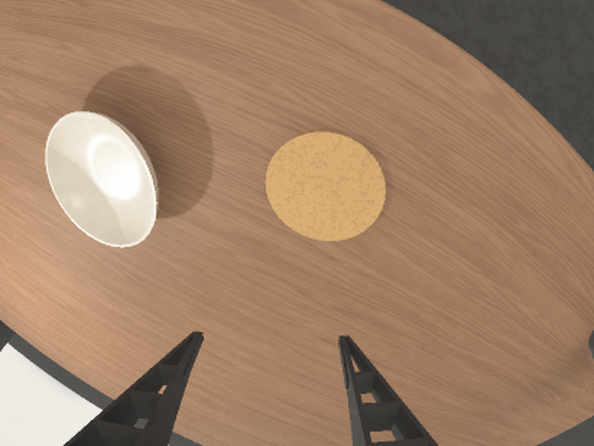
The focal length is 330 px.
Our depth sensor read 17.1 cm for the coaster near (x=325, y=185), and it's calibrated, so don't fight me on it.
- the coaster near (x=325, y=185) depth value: 17.1 cm
